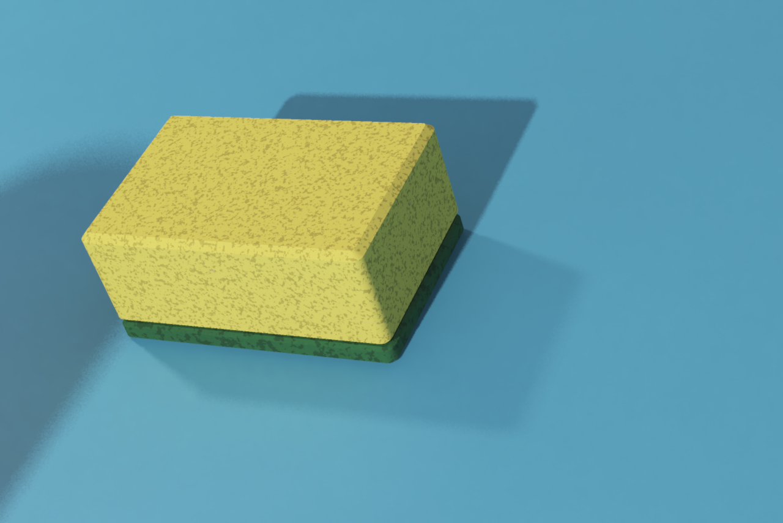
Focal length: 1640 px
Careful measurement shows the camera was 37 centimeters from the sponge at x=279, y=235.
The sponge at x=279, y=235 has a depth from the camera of 37 centimeters.
